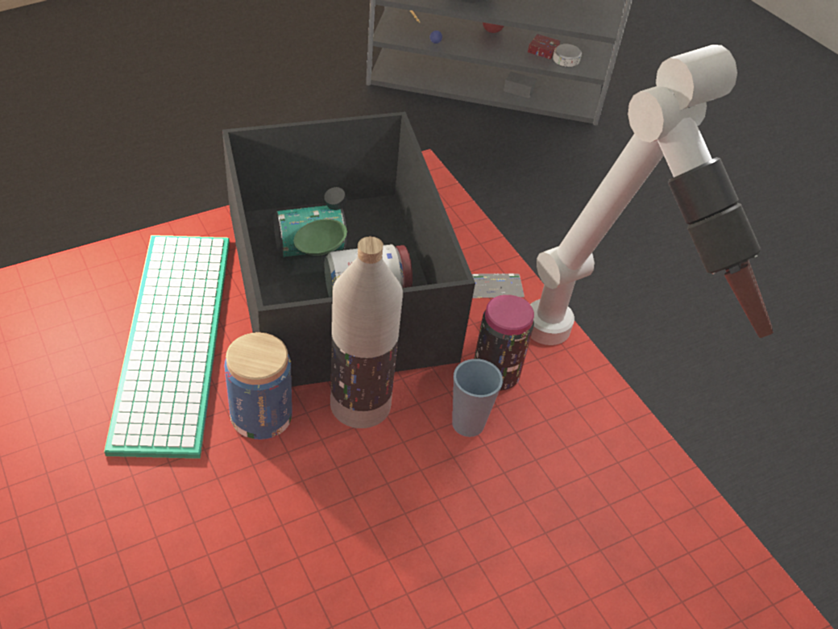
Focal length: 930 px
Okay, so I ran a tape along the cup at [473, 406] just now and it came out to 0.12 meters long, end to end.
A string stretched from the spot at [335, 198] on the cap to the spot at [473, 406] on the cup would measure 0.49 meters.
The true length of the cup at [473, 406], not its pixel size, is 0.12 meters.
